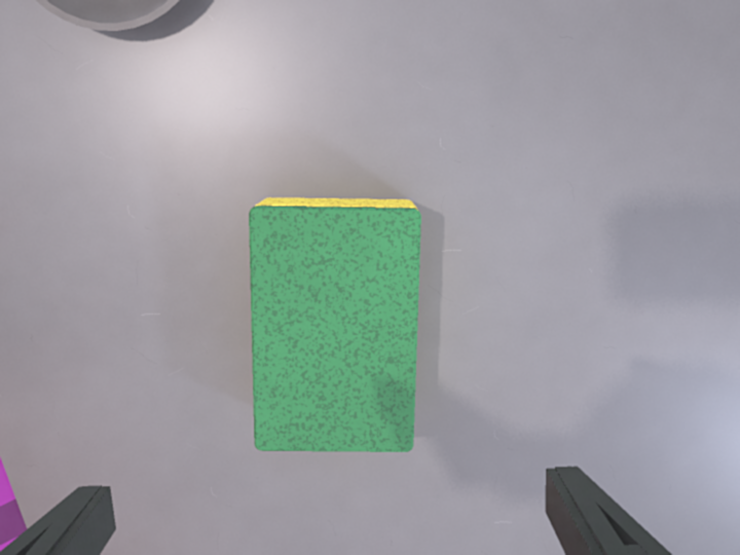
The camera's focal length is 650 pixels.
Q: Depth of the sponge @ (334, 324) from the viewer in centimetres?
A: 28.3
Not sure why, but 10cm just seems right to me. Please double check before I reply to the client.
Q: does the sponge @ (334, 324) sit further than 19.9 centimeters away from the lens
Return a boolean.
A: True
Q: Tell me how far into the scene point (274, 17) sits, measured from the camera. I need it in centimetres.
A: 29.3
